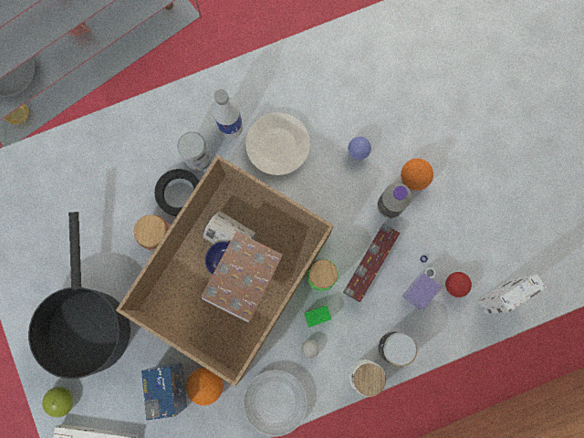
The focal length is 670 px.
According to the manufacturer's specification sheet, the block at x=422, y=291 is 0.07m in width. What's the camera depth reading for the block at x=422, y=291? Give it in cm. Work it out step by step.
Actual size ~ 7.0 cm (as stated)
Edges: (411, 304), (431, 279)
Apparent size = sqrt((431 - 411)**2 + (304 - 279)**2) = 32 px
Distance = focal length * actual size / apparent size = 670 * 7.0 / 32 = 146.6 cm
